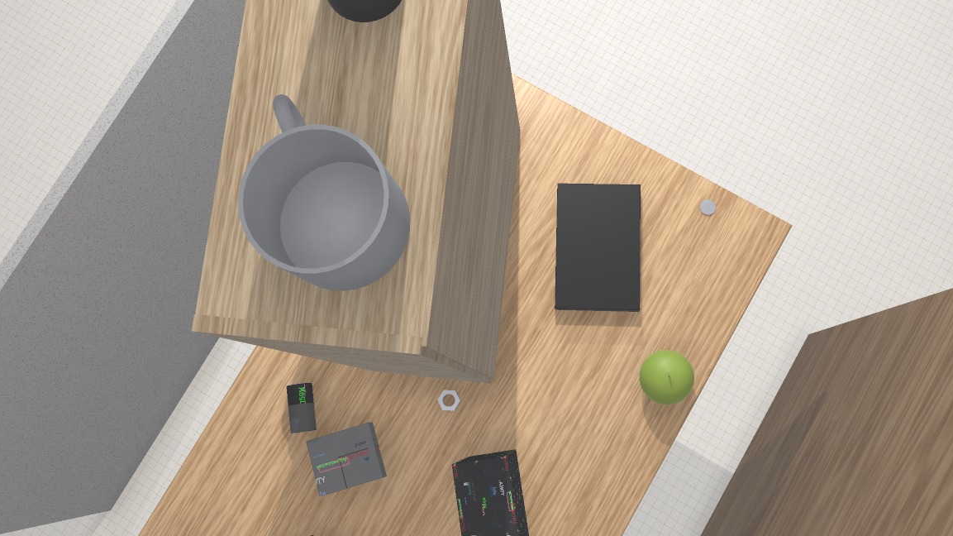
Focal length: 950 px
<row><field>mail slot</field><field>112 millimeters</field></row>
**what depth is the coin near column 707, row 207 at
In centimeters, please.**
127.2 centimetres

